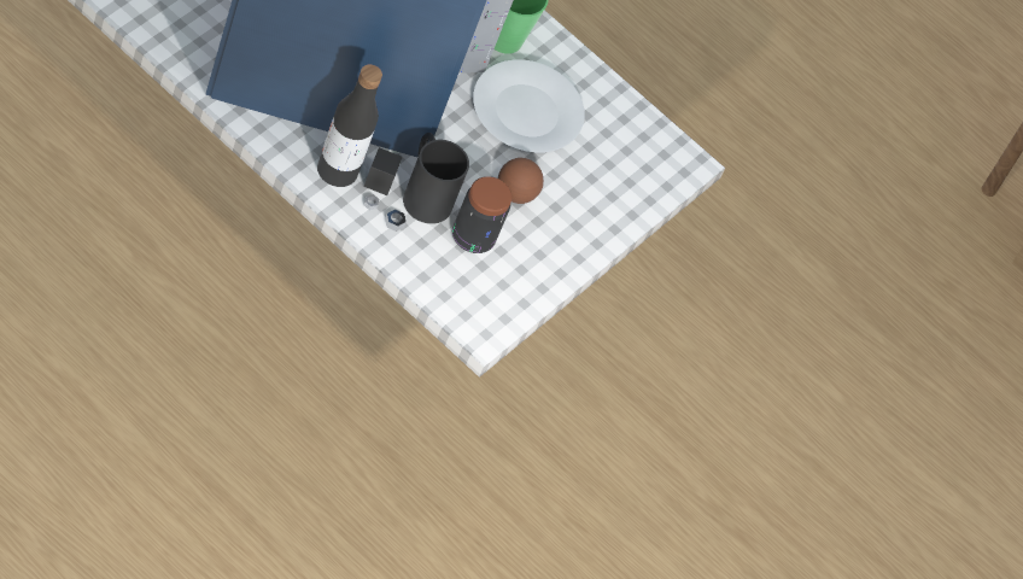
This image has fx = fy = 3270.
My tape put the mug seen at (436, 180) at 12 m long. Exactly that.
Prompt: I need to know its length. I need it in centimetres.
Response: It looks closer to 12 cm, so I'd double-check that 12 m.

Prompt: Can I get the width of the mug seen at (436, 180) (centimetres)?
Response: About 7 cm

